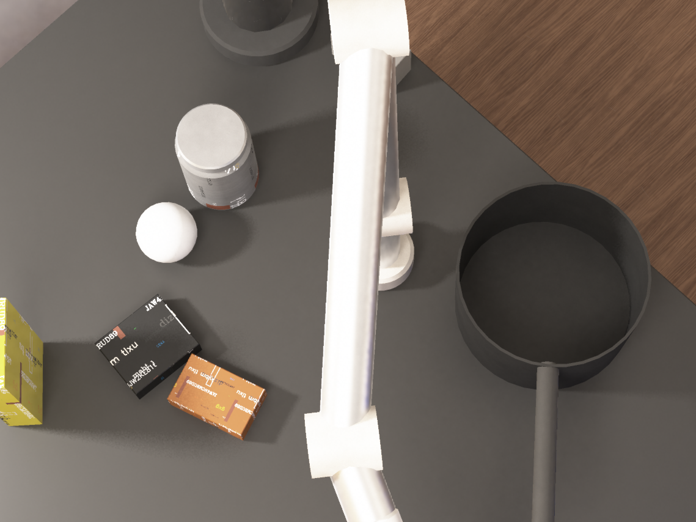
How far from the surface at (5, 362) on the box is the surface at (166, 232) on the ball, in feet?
0.8 feet
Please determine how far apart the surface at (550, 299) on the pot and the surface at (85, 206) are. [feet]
1.7 feet
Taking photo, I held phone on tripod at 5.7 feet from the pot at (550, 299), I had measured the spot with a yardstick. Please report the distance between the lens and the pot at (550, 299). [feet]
5.7 feet
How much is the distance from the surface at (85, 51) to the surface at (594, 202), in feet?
2.1 feet
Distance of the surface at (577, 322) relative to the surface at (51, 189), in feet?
2 feet
